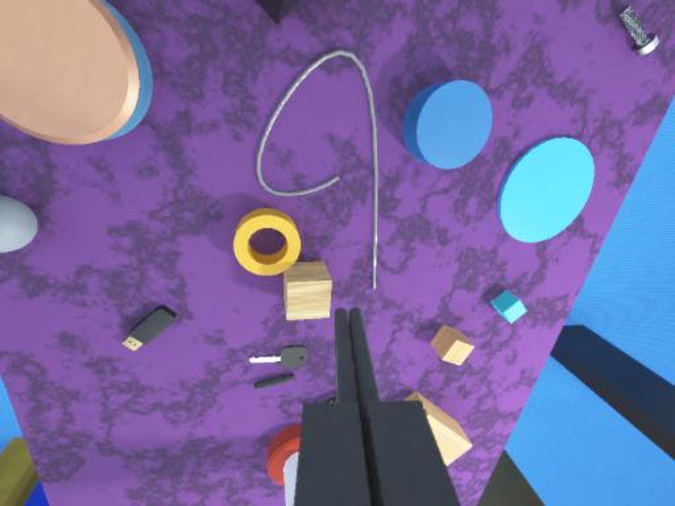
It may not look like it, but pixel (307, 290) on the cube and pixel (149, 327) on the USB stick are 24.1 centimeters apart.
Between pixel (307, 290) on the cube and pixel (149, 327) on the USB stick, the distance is 24.1 centimeters.
